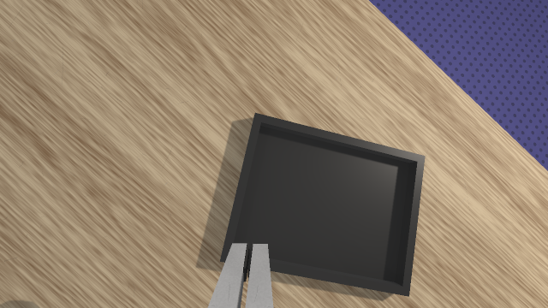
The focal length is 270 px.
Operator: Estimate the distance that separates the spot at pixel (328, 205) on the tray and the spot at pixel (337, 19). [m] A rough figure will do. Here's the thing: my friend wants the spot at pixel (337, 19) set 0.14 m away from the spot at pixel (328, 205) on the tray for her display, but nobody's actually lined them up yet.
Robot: About 0.18 m.
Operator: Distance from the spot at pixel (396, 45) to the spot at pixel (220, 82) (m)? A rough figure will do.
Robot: About 0.18 m.
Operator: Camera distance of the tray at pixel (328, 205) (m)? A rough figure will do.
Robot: About 0.24 m.
